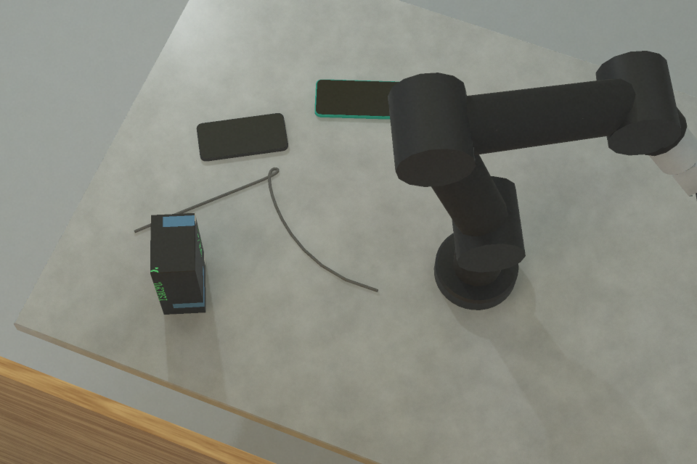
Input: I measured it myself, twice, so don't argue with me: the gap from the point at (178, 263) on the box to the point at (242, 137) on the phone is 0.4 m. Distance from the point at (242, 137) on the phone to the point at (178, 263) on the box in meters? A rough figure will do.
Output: 0.4 m
